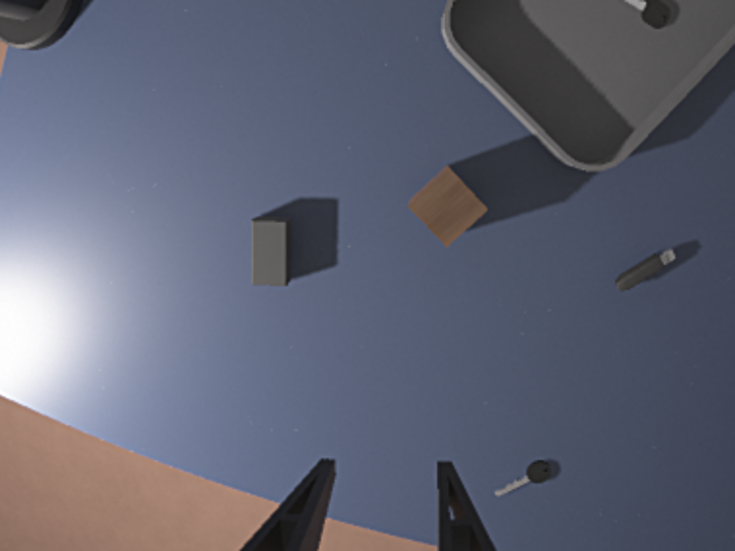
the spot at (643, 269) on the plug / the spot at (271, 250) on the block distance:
27.7 centimeters
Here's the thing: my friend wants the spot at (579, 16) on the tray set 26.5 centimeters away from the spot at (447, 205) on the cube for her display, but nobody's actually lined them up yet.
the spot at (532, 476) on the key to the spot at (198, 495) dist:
101.7 centimeters
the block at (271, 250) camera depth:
44.2 centimeters
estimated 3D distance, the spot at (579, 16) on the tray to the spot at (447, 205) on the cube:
17.3 centimeters
